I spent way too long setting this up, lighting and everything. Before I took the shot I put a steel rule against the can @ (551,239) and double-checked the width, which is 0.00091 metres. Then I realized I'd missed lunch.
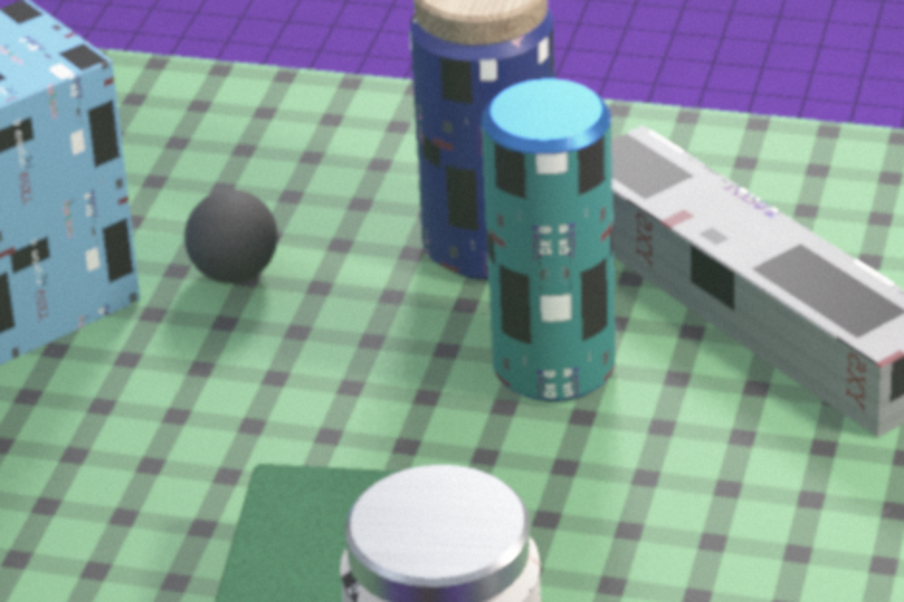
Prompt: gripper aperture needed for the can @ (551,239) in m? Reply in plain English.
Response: About 0.05 metres, going by the photo. Is 0.00091 metres a typo?

